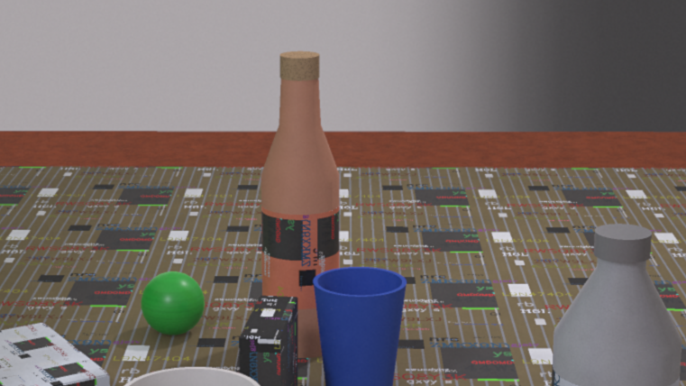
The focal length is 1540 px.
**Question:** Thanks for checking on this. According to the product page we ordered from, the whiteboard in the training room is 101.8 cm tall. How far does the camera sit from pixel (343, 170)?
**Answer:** 174.7 cm.

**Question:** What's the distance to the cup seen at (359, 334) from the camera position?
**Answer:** 106.8 cm.

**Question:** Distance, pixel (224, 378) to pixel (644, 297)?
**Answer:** 26.2 cm.

